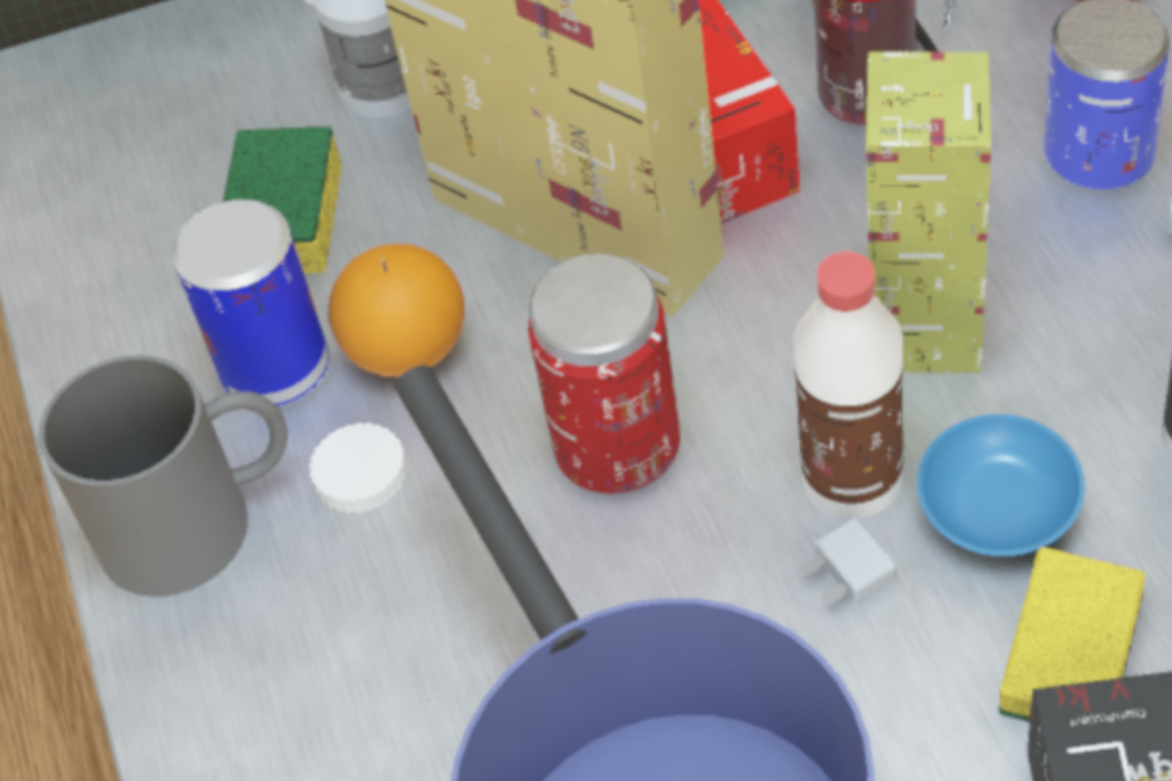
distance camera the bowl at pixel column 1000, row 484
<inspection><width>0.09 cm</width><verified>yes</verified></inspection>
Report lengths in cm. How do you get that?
0.09 cm can't be right, so I'll go by the picture.
Real size ≈ 9.1 cm
Opposite edges: (945, 429), (1056, 540)
Size in the image = √((1056 - 945)² + (540 - 429)²) = 157 px
Focal length ≈ 2180 px
Depth = focal length × real size / size in the image = 2180 × 9.1 / 157 = 126.4 cm
